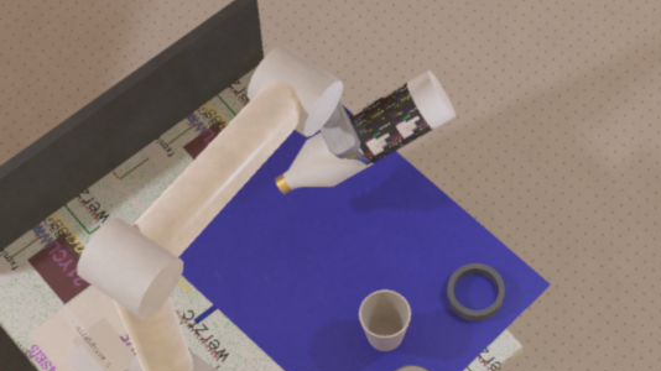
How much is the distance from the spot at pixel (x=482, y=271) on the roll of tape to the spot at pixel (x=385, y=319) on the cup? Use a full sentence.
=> From the spot at pixel (x=482, y=271) on the roll of tape to the spot at pixel (x=385, y=319) on the cup it is 0.18 m.
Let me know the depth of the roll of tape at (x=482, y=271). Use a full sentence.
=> The roll of tape at (x=482, y=271) has a depth from the camera of 3.6 m.
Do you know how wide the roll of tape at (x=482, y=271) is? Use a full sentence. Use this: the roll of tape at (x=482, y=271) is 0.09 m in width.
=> For the roll of tape at (x=482, y=271), the width is 0.09 m.
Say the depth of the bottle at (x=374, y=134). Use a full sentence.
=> The camera is separated from the bottle at (x=374, y=134) by 3.3 m.
